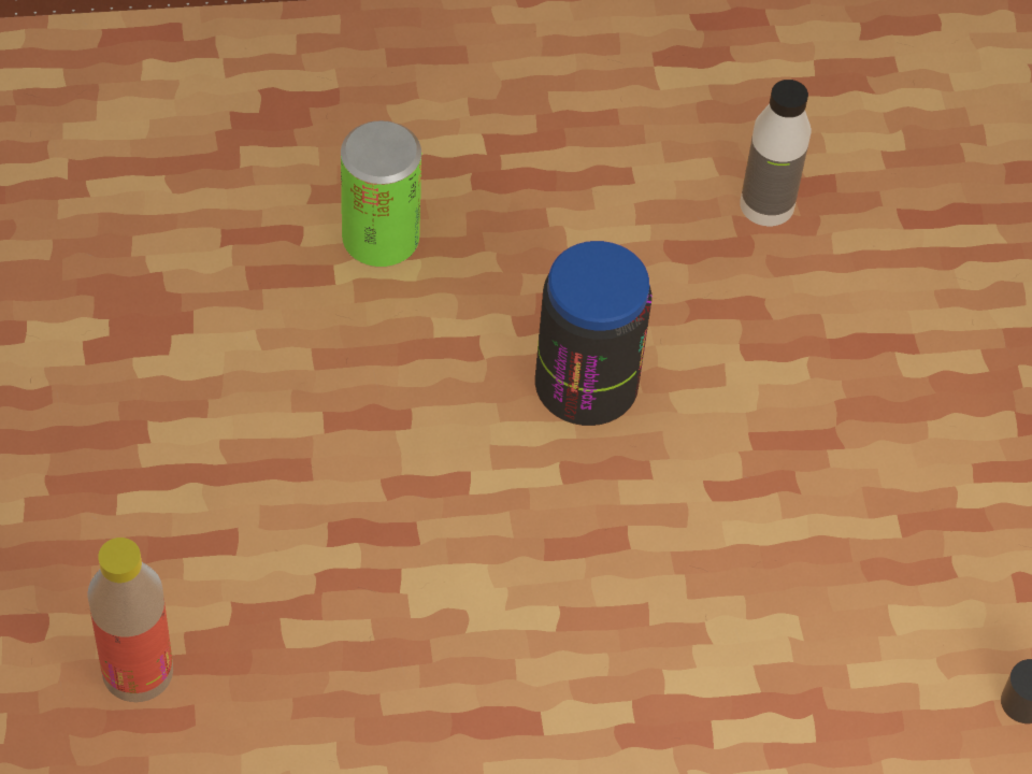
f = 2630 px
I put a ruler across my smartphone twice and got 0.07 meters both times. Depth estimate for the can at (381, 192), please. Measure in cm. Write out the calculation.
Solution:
Physical size ≈ 6.4 cm
Edge pixels: (341, 194), (419, 194)
Size in pixels = 419 - 341 = 78 px
Depth = focal length * physical size / size in pixels = 2630 * 6.4 / 78 = 215.8 cm
